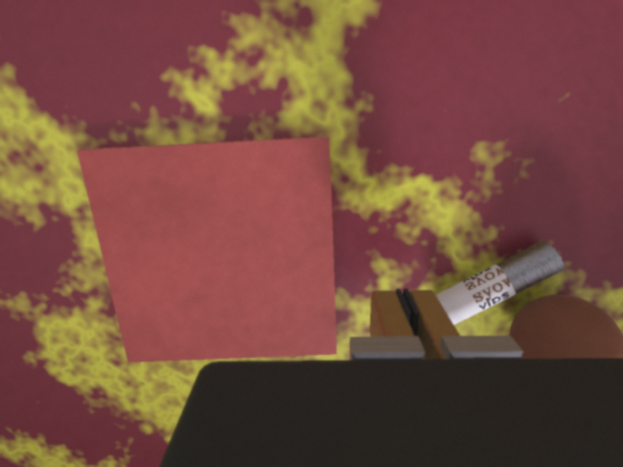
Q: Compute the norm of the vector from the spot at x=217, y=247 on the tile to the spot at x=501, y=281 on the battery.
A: 117 mm.
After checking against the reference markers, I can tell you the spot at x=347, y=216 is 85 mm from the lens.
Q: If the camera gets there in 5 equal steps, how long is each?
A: 17 mm.
